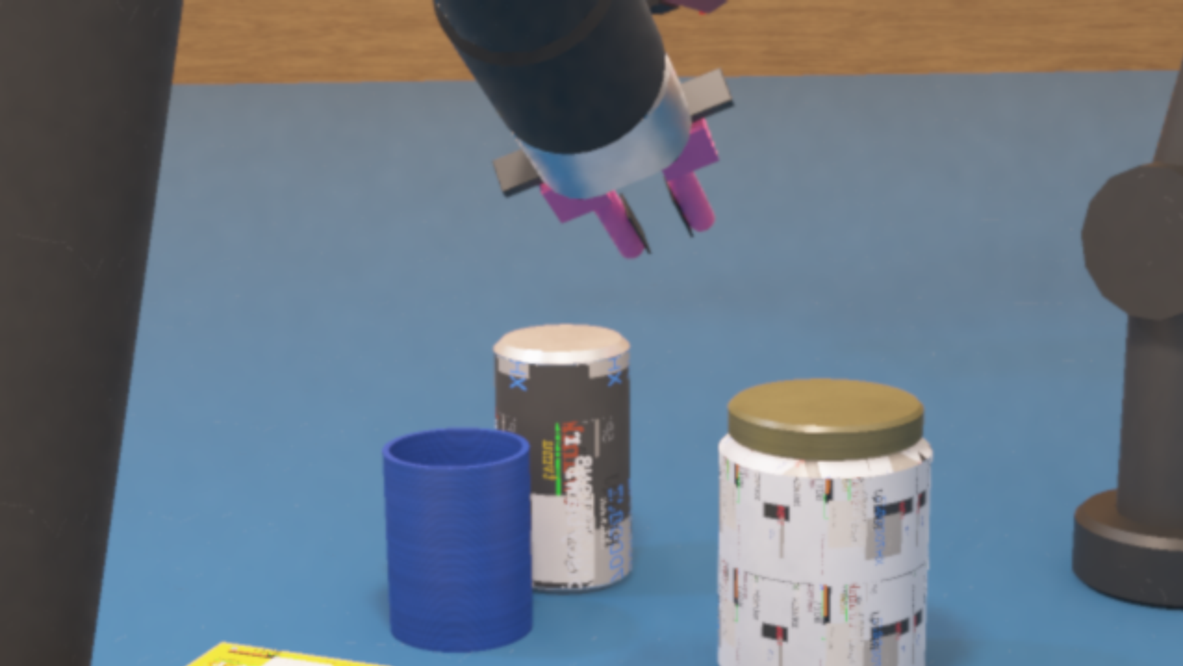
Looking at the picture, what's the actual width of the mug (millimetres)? ~66 millimetres
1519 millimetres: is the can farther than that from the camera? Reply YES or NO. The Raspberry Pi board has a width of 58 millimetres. NO
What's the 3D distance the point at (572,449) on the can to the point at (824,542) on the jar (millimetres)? ~175 millimetres
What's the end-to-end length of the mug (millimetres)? ~109 millimetres
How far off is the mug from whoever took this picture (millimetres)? ~913 millimetres
